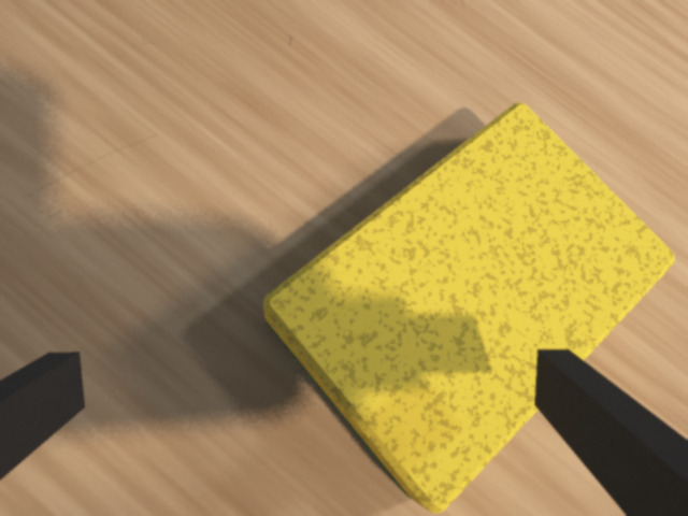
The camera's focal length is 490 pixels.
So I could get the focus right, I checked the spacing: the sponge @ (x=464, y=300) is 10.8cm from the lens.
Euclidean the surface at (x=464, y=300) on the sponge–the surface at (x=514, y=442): 4cm
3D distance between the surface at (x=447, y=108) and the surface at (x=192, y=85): 7.4cm
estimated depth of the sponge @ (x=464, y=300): 10.8cm
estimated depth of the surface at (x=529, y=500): 11.6cm
